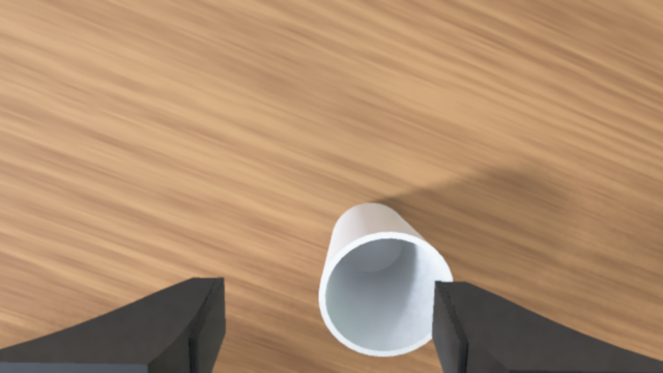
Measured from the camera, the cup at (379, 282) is 383mm away.
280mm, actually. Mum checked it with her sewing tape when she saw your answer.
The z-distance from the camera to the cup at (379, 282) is 280mm.
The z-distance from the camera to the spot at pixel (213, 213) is 282mm.
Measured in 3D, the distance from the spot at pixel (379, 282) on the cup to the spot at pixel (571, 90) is 122mm.
